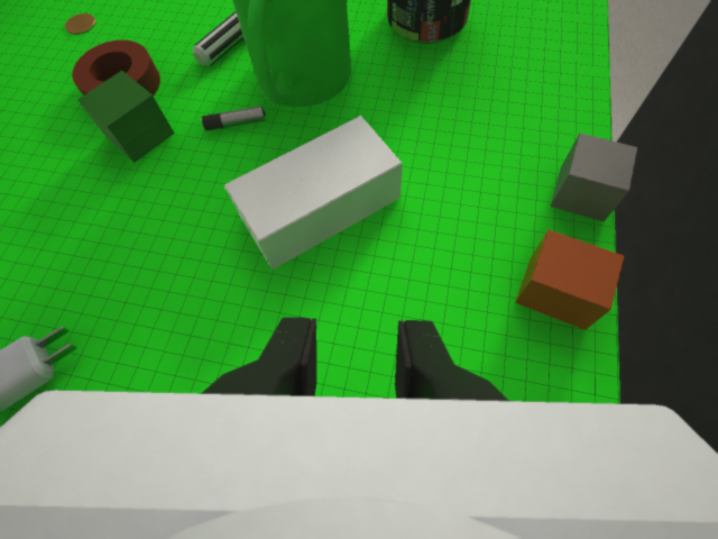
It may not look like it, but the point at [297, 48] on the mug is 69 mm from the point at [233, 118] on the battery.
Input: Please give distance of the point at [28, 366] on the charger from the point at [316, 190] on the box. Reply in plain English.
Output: The point at [28, 366] on the charger and the point at [316, 190] on the box are 184 mm apart.
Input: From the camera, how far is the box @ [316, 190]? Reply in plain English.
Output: The box @ [316, 190] has a depth from the camera of 265 mm.
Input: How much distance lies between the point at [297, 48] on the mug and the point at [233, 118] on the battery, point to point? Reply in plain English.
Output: The segment joining the point at [297, 48] on the mug and the point at [233, 118] on the battery has a length of 69 mm.
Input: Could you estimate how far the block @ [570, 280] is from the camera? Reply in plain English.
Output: The scene depth at the block @ [570, 280] is 237 mm.
